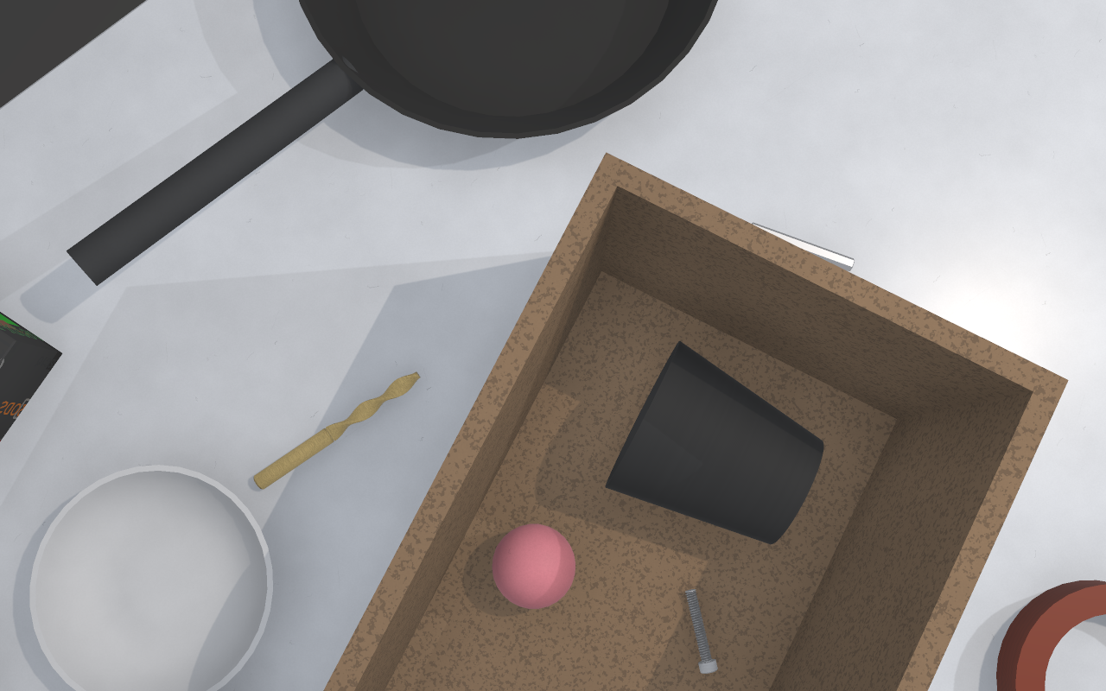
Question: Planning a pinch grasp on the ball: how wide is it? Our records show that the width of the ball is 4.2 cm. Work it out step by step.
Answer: Real size = 4.2 cm (as stated)
So the width is 4.2 cm.
